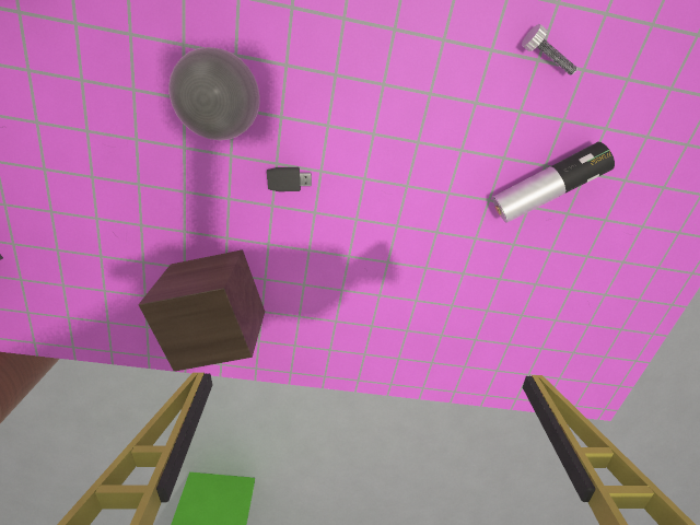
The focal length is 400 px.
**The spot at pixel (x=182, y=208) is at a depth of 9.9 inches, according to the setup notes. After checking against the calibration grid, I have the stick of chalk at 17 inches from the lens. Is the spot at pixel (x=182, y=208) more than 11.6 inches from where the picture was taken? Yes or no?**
No.

